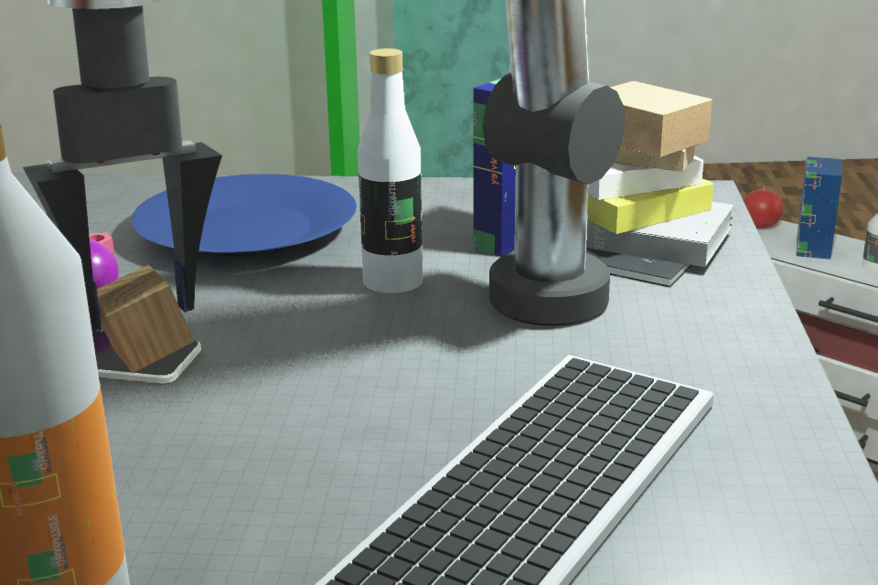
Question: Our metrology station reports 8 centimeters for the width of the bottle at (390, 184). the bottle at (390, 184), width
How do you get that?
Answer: True size = 8.0 cm (as stated)
So the width is 8.0 cm.
